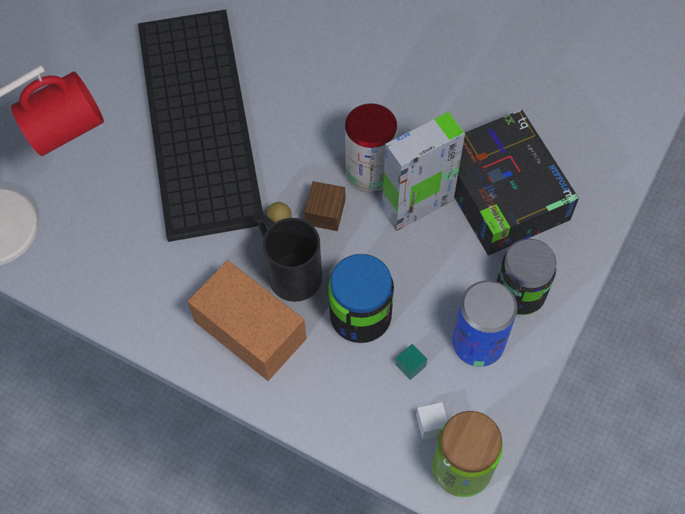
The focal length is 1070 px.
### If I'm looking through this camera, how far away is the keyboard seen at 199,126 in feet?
~4.9 ft

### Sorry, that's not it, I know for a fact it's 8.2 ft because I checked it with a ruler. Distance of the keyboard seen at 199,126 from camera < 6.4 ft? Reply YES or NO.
NO

